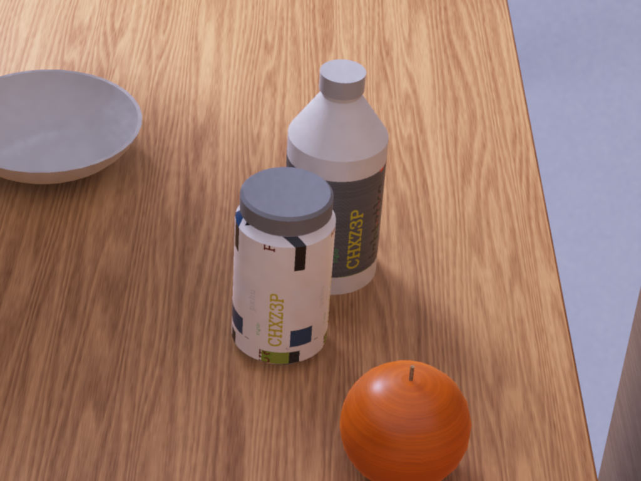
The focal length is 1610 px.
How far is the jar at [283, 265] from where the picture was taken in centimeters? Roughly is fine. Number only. 99
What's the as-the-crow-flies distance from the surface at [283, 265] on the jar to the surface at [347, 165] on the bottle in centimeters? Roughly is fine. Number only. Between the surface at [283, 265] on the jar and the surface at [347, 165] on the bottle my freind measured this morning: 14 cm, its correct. 14
